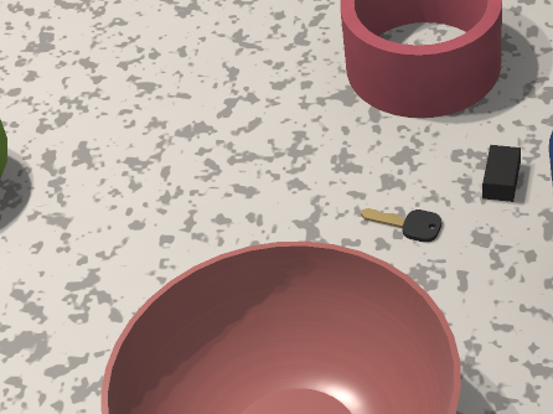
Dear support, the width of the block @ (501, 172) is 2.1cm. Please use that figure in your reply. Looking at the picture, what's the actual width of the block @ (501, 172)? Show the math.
Real span = 2.1 cm (your figure)
No estimate is needed, so the answer is 2.1 cm.
